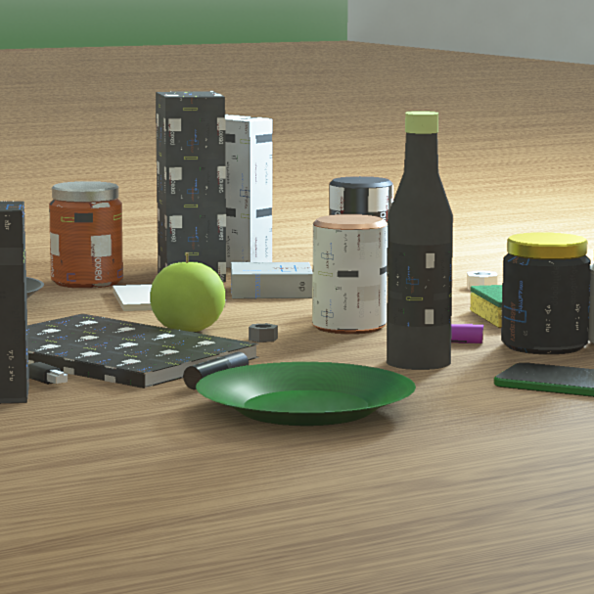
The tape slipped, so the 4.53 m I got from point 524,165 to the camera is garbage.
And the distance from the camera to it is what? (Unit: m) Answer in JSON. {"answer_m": 3.28}
